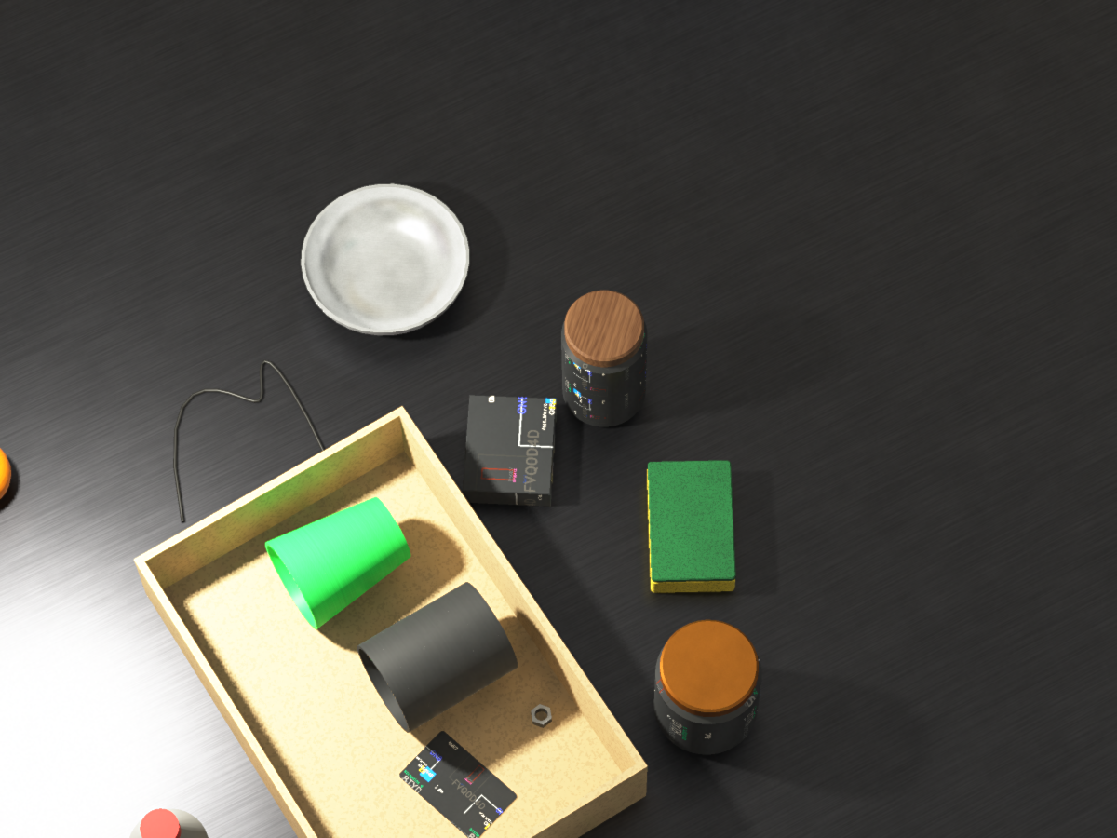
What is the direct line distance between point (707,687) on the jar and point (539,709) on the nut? 0.5 ft
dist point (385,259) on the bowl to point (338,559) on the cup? 1.1 ft
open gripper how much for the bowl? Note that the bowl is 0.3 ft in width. 0.3 ft
